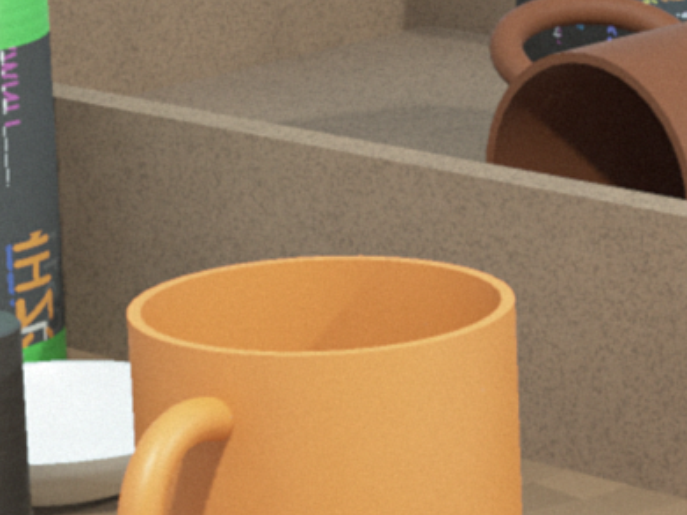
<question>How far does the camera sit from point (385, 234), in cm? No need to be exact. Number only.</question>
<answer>131</answer>
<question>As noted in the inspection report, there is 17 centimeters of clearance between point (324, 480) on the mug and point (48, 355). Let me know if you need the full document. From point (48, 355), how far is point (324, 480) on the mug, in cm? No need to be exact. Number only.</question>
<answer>17</answer>
